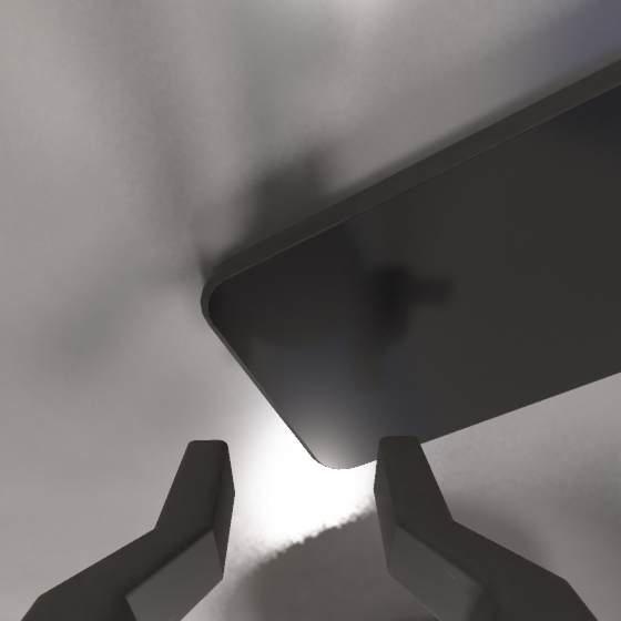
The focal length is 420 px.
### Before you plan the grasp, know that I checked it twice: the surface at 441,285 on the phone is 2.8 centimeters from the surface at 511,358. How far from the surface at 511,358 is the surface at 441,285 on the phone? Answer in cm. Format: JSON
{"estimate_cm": 2.8}

